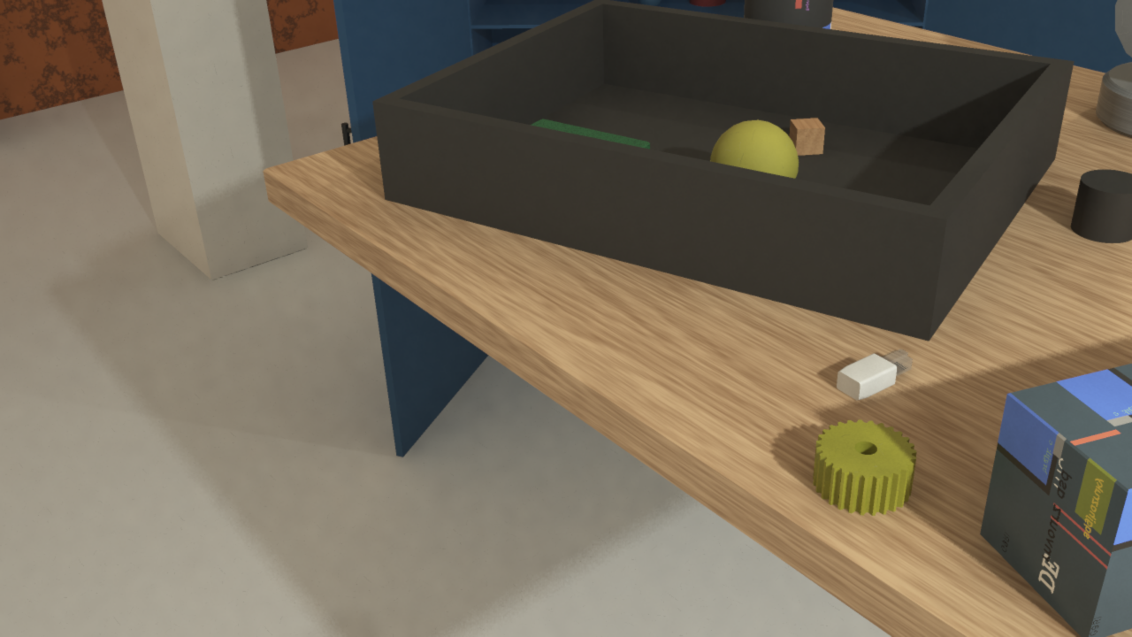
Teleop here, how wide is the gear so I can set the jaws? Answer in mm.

about 43mm

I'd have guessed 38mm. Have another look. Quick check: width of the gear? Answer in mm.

about 43mm

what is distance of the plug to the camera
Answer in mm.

about 586mm

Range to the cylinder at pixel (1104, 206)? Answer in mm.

about 719mm

